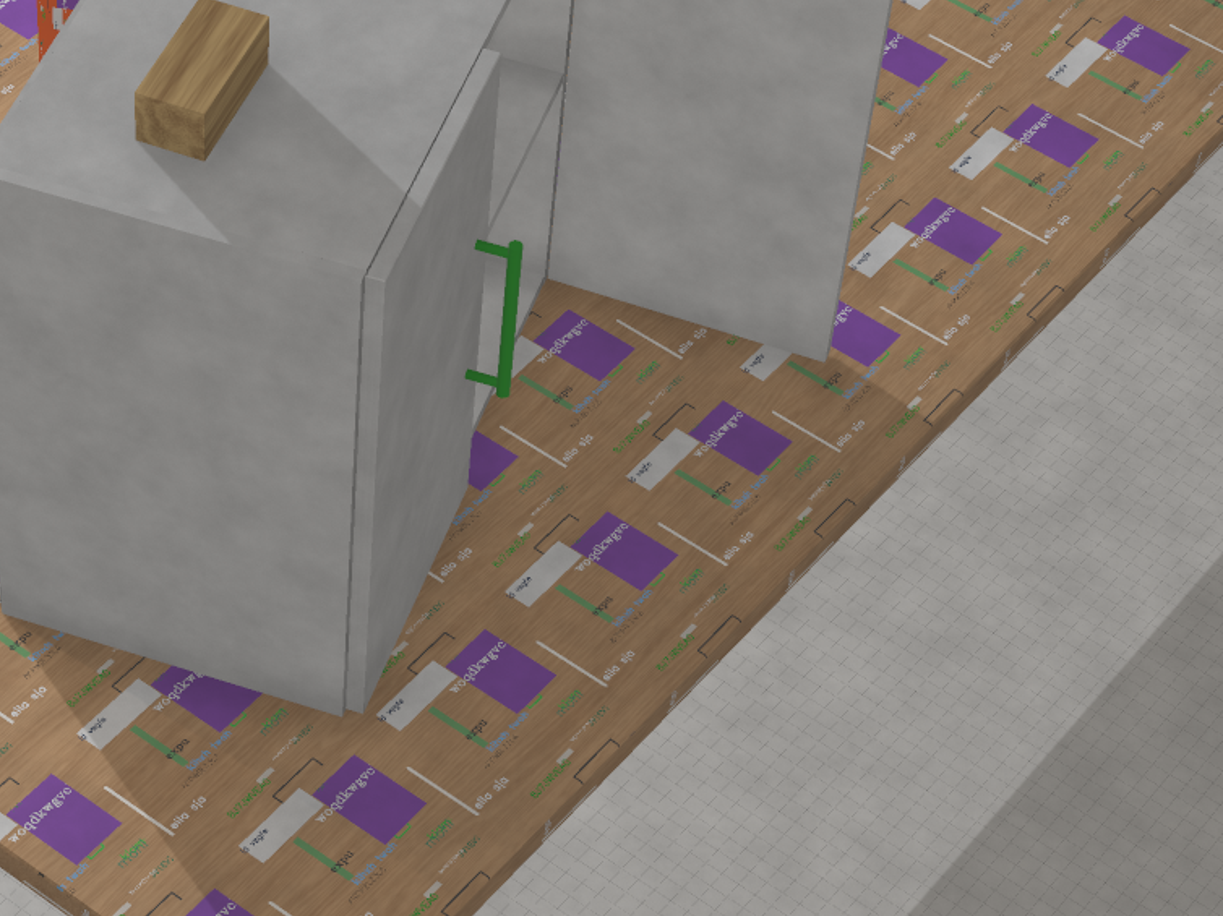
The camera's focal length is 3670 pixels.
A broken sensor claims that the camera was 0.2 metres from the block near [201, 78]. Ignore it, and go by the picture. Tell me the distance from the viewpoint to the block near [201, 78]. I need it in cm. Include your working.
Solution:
Real size ≈ 6.4 cm
Edges: (162, 52), (241, 104)
Size in pixels = √((241 − 162)² + (104 − 52)²) = 95 px
Distance = focal length × real size / size in pixels = 3670 × 6.4 / 95 = 247.2 cm
